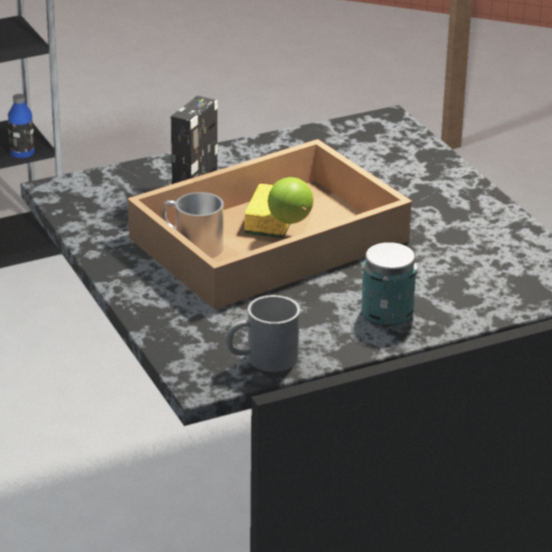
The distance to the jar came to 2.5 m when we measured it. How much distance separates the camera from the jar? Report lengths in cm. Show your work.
Depth = 250.0 cm (your figure)
Answer: 250.0 cm
